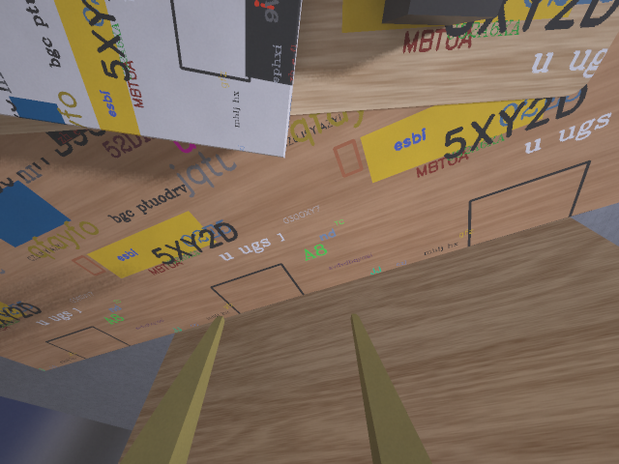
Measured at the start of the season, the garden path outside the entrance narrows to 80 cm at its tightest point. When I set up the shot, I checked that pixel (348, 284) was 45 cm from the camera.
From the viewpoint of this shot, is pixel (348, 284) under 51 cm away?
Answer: Yes.
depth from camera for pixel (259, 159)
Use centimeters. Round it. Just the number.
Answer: 15
